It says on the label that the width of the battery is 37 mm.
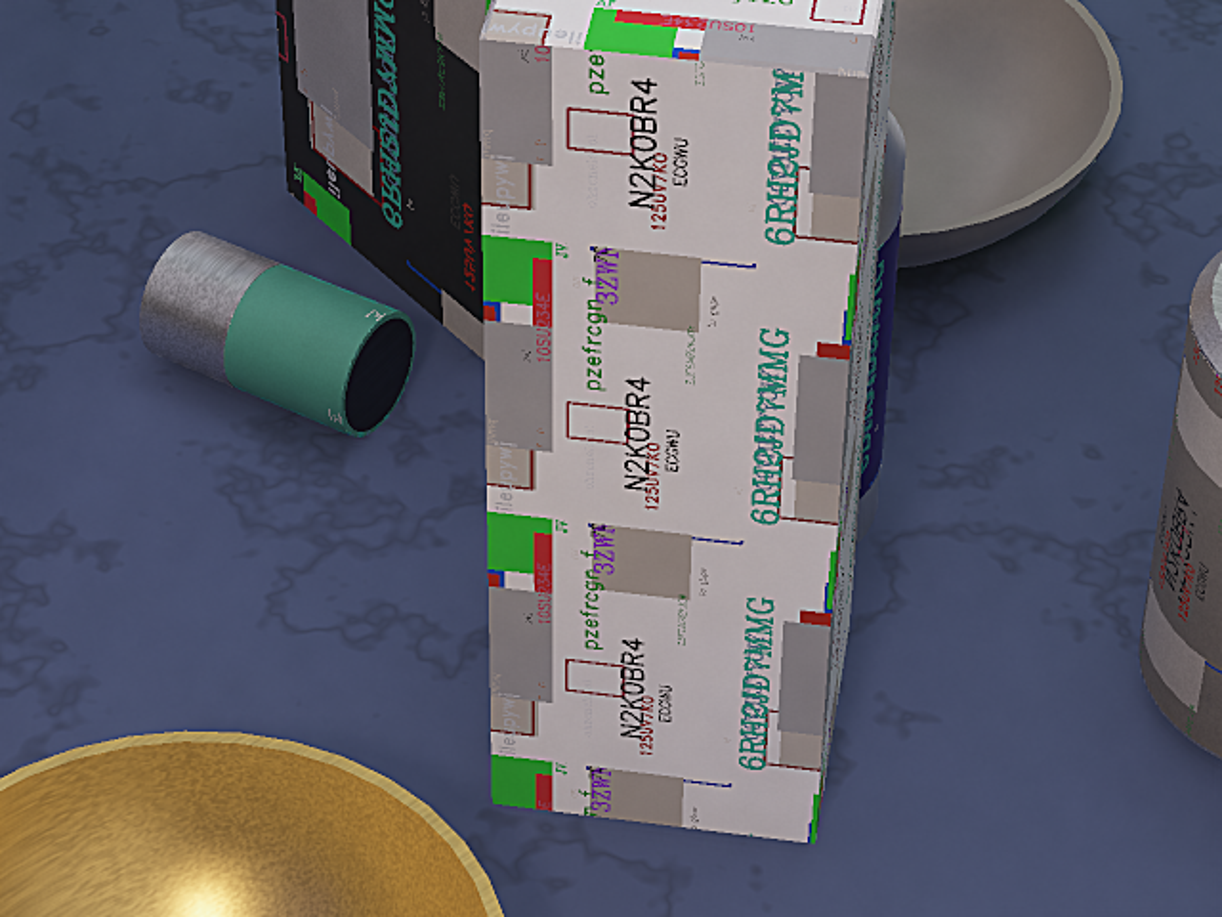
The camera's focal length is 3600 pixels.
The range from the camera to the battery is 999 mm.
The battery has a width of 37 mm.
